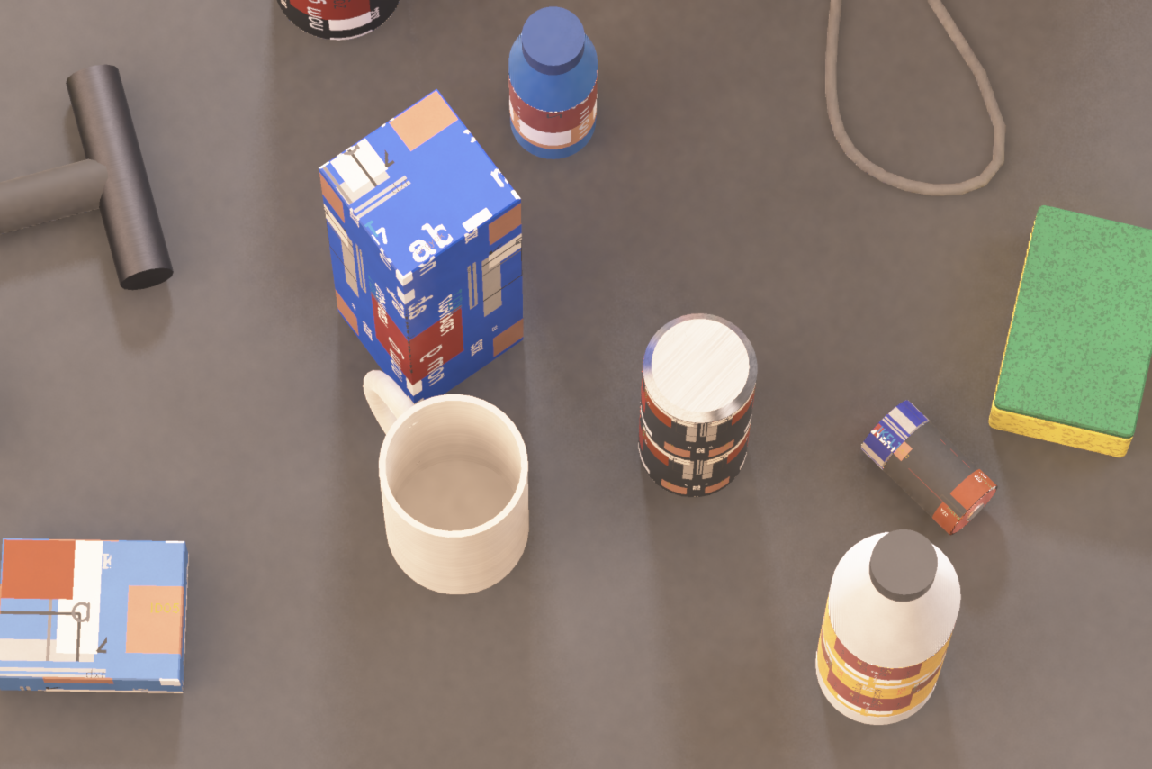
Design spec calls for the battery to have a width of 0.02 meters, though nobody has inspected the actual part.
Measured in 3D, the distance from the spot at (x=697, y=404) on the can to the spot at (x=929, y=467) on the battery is 0.15 meters.
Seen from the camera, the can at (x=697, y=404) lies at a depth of 2.26 meters.
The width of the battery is 0.03 meters.
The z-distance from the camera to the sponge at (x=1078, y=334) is 2.37 meters.
